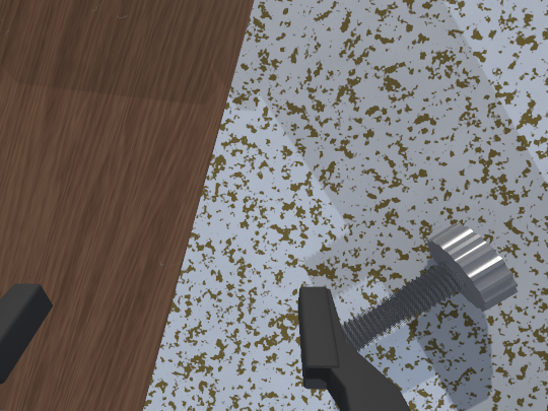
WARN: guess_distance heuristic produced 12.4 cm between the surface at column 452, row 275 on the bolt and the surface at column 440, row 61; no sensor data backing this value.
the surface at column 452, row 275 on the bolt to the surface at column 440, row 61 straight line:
10.9 cm
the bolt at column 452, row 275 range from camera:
15.5 cm
